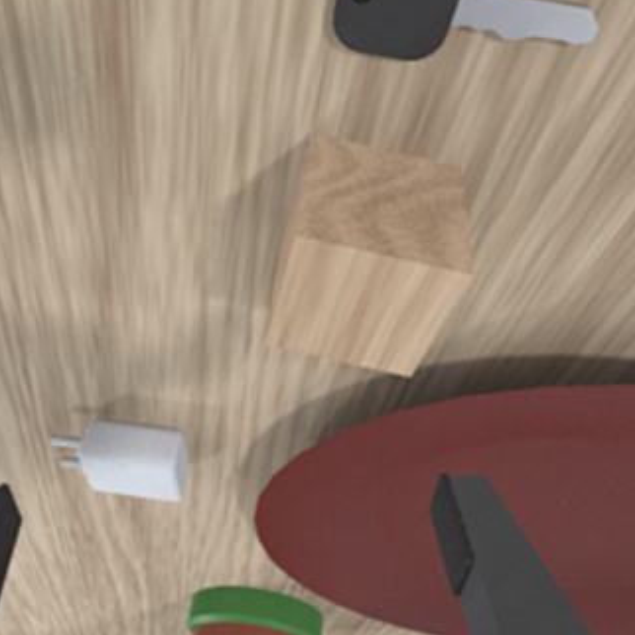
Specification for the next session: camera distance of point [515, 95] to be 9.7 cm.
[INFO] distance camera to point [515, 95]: 13.9 cm.
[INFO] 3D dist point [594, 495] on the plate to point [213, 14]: 22.5 cm.
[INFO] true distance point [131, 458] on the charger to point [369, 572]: 14.8 cm.
